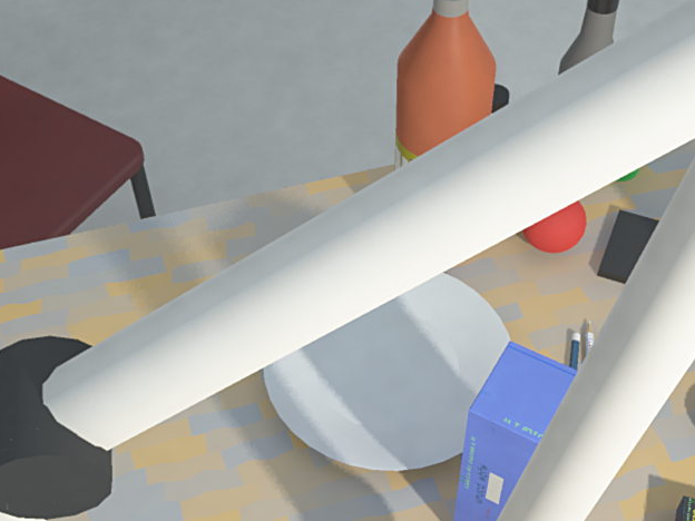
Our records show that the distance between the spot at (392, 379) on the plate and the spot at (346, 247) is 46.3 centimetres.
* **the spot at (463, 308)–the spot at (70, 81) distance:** 134.3 centimetres.
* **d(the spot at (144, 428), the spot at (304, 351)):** 42.9 centimetres.
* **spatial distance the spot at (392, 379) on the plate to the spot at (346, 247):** 46.3 centimetres.
